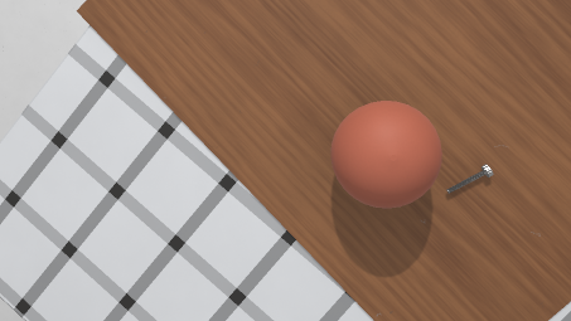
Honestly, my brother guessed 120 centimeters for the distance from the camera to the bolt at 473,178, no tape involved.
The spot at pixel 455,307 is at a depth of 30.3 centimeters.
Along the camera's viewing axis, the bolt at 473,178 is 29.2 centimeters out.
